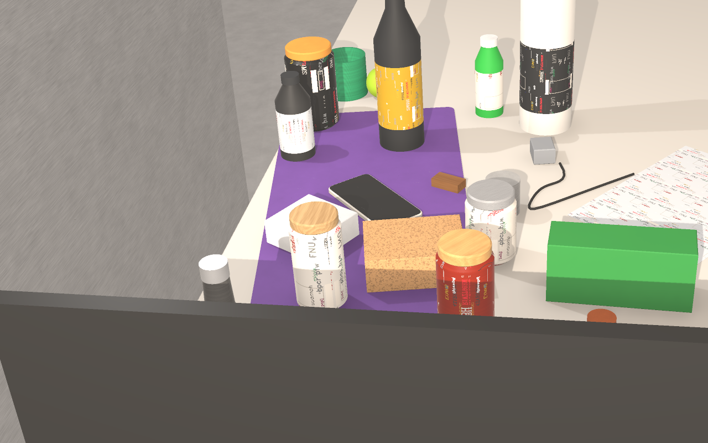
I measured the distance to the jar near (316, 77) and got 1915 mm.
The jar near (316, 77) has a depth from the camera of 1915 mm.
